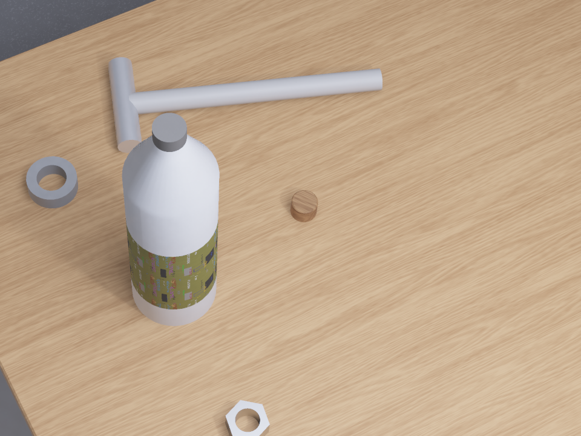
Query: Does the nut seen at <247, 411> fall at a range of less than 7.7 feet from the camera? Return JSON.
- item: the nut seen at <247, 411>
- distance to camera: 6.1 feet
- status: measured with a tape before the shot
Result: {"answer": true}
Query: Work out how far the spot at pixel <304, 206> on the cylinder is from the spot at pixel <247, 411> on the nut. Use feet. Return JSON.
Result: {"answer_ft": 1}
